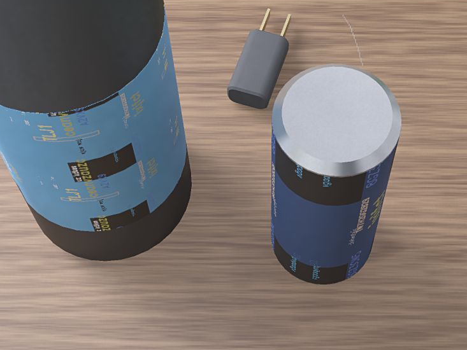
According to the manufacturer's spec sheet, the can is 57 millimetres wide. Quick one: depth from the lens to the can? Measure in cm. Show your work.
Physical span ≈ 5.7 cm (given)
Edges: (271, 174), (389, 174)
Span in the image = 389 − 271 = 118 px
Focal length ≈ 970 px
Depth = focal length × physical span / span in the image = 970 × 5.7 / 118 = 46.9 cm
